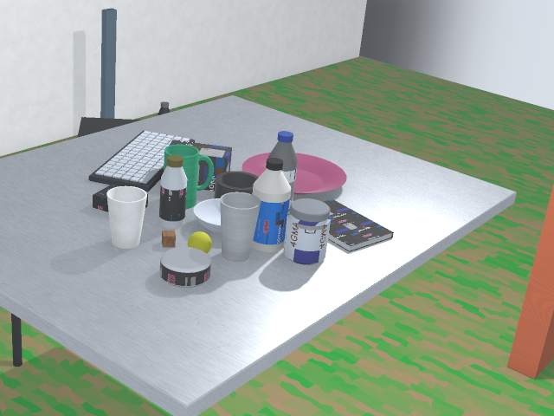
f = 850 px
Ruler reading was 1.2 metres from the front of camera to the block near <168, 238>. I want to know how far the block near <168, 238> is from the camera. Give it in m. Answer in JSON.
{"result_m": 1.2}
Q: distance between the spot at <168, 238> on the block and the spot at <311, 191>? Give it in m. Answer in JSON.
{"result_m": 0.31}
